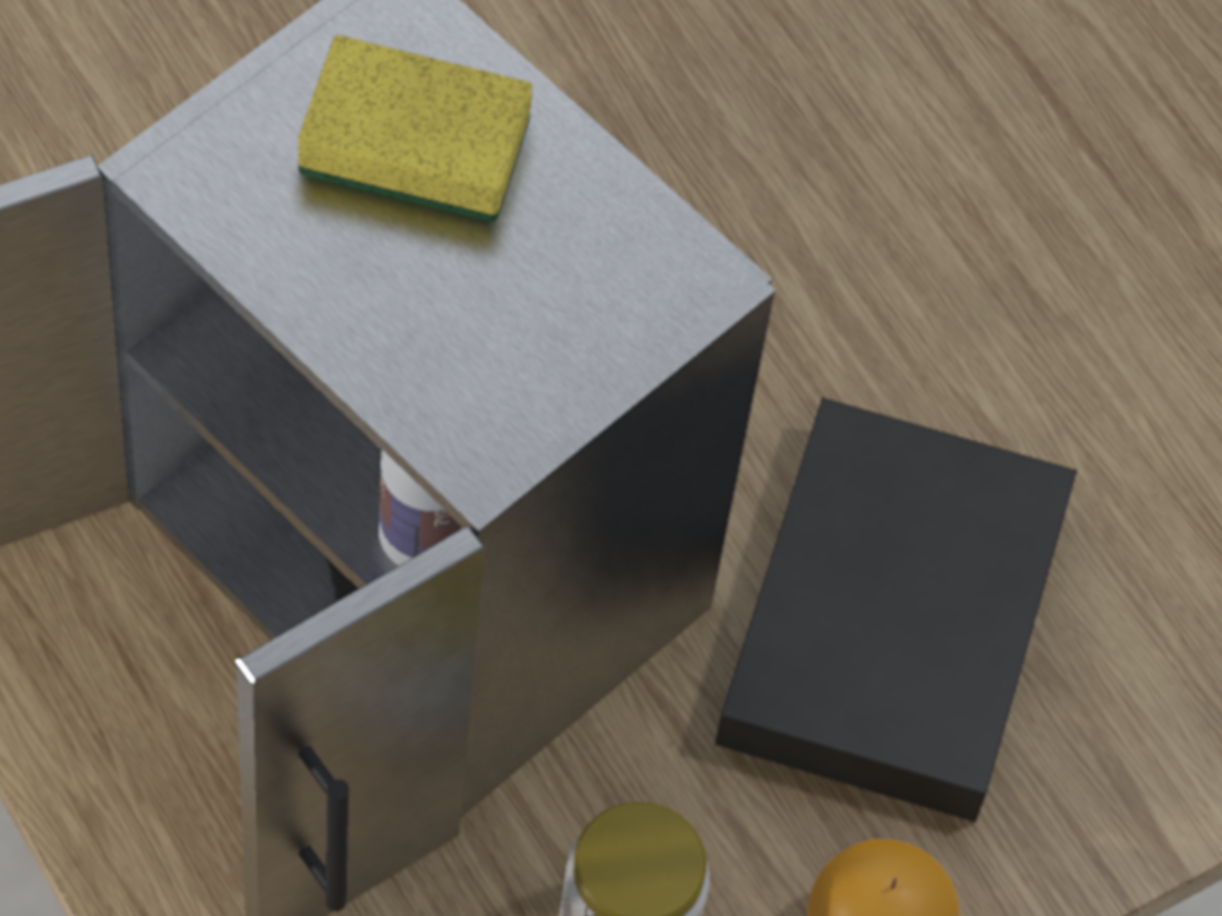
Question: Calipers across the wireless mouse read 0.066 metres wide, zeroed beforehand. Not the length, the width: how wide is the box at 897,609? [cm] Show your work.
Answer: Depth ≈ 221.5 cm
Edge pixels: (767, 572), (1028, 646)
Span in pixels = √((1028 − 767)² + (646 − 572)²) = 271 px
Focal length ≈ 3970 px
Actual span = depth × span in pixels / focal length = 221.5 × 271 / 3970 = 15.1 cm
